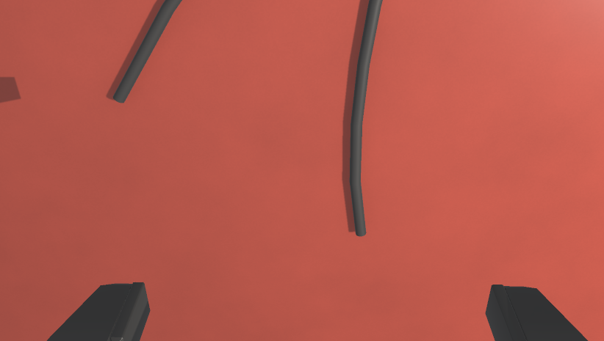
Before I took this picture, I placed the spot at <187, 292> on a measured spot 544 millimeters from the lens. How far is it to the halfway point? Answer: 272 millimeters
